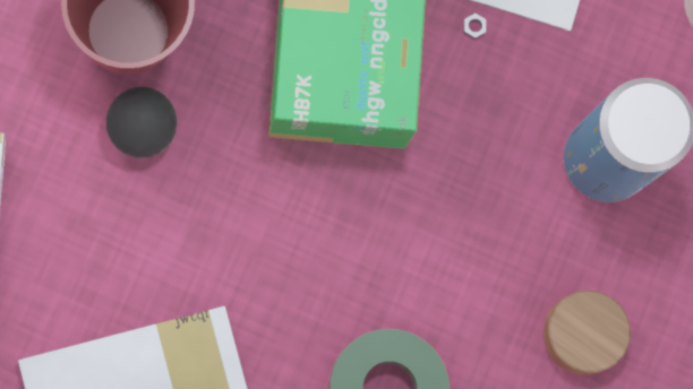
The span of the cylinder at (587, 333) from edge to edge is 5 cm.
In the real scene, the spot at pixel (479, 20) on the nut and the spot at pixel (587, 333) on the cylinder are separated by 20 cm, point to point.
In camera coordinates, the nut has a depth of 158 cm.
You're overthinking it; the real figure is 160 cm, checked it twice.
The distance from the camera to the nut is 160 cm.
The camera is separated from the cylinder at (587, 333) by 154 cm.
